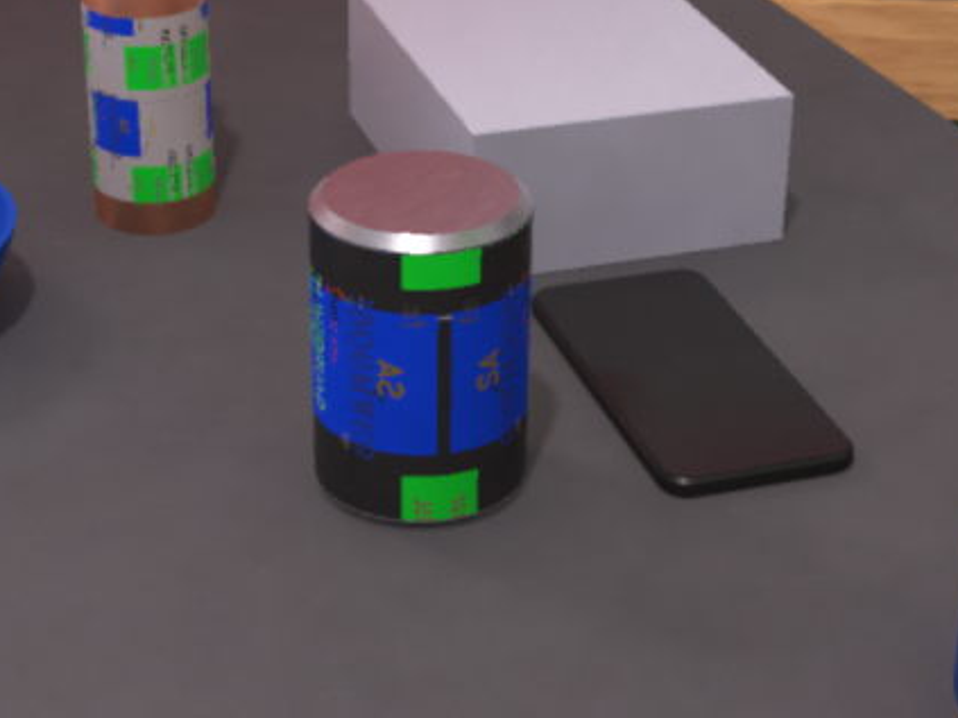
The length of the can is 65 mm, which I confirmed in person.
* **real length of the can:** 65 mm
